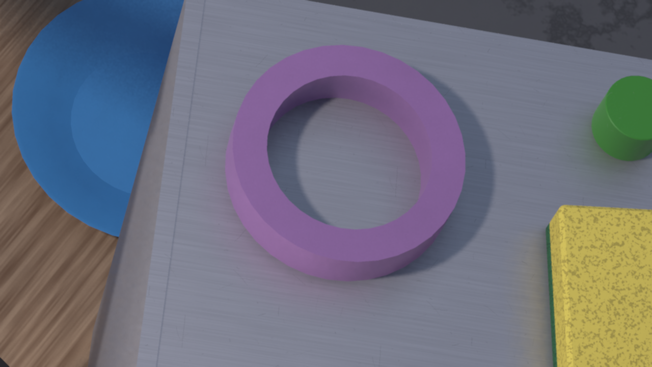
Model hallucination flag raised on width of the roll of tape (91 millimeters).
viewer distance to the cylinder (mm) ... 1188
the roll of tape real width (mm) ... 106
